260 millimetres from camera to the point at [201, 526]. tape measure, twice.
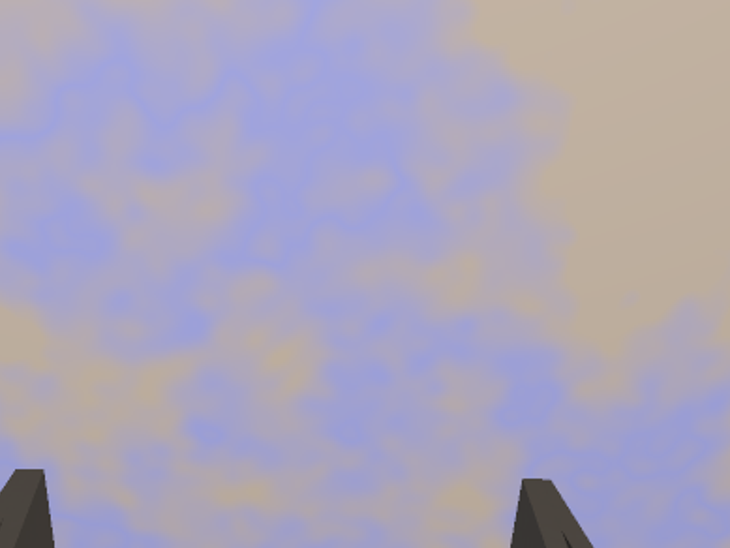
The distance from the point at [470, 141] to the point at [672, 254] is 56 millimetres.
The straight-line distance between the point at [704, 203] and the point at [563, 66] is 47 millimetres.
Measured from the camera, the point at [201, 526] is 260 millimetres away.
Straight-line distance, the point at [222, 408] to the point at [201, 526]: 41 millimetres.
